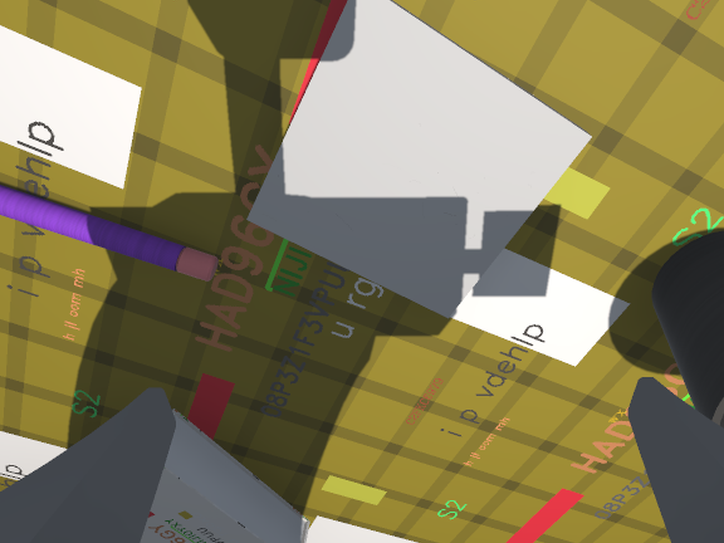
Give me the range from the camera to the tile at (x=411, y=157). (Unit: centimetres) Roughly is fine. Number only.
18
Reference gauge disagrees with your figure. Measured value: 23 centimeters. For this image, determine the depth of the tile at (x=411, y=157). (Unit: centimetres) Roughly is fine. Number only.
23
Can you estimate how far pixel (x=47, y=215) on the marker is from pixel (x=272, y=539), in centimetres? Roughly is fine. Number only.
26
